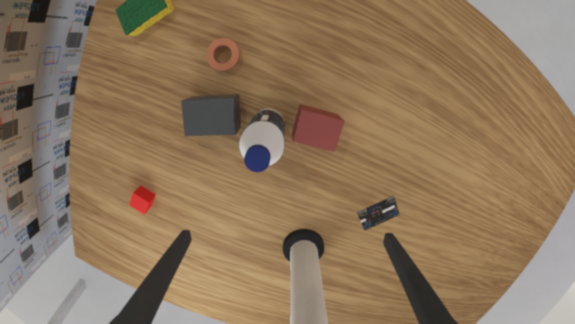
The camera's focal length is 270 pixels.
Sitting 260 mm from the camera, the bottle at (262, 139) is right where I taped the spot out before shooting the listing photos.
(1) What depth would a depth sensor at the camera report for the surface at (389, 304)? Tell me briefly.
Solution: The camera is separated from the surface at (389, 304) by 523 mm.
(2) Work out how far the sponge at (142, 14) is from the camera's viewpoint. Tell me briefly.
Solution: Seen from the camera, the sponge at (142, 14) lies at a depth of 292 mm.
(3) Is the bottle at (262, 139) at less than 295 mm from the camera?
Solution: Yes
